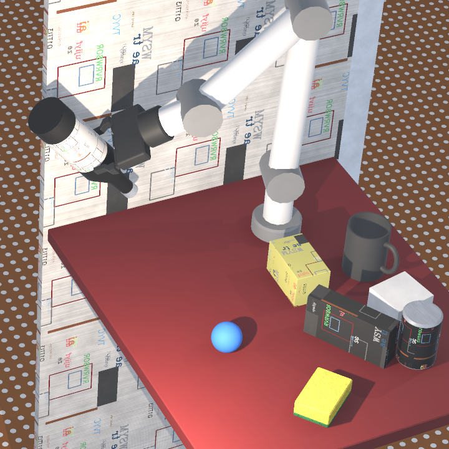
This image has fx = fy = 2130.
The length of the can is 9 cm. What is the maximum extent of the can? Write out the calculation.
True size = 9.0 cm (your figure)
Answer: 9.0 cm
